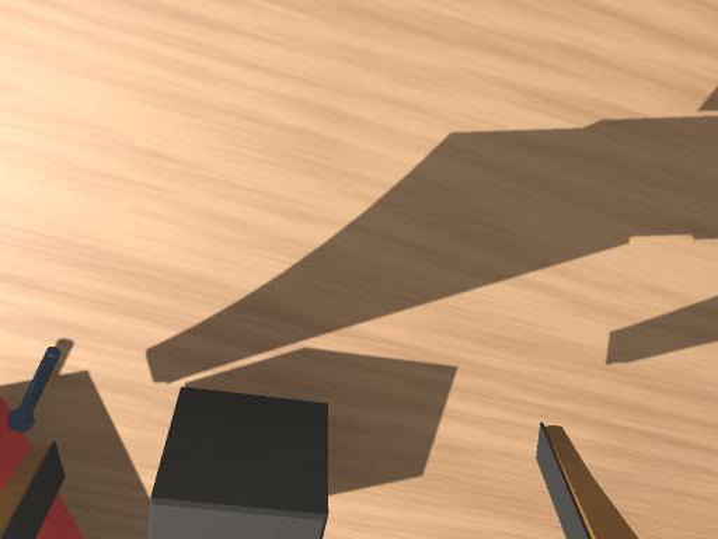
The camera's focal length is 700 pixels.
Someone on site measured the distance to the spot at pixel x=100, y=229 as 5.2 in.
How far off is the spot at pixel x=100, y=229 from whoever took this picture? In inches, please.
5.2 in
